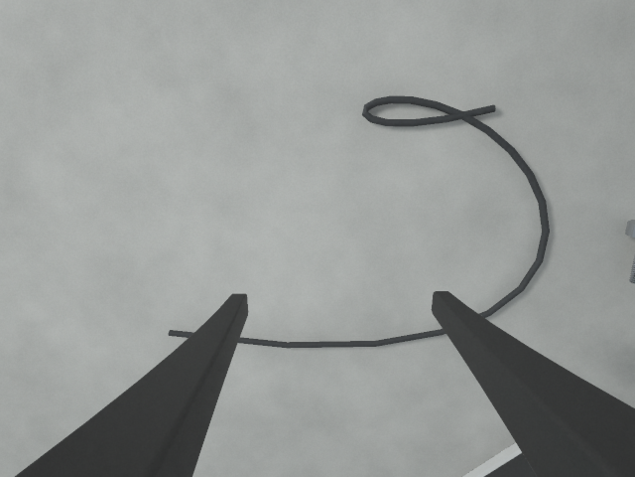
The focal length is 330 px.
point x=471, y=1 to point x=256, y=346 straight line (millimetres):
230
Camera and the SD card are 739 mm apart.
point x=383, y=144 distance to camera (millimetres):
182
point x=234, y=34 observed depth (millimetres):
168
